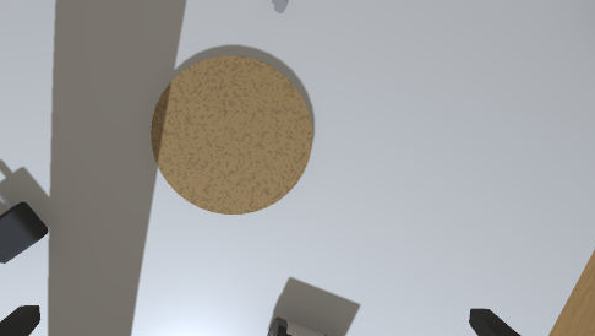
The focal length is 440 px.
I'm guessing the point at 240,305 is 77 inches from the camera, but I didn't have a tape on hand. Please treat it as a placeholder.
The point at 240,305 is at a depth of 12 inches.
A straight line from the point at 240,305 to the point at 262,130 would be 5 inches long.
